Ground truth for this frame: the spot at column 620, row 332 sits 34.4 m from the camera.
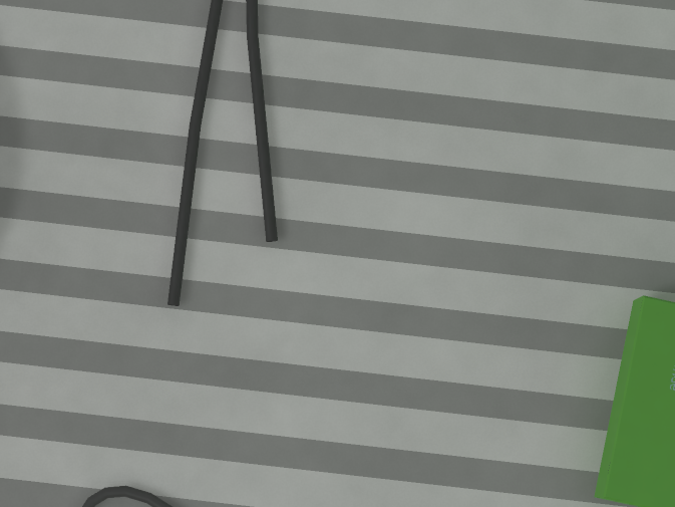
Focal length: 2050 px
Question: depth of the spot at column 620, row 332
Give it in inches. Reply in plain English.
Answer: 34.4 m can't be right. It looks like about 34.4 inches.

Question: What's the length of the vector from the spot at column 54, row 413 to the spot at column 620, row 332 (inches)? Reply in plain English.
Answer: Somewhere around 9.5 inches.

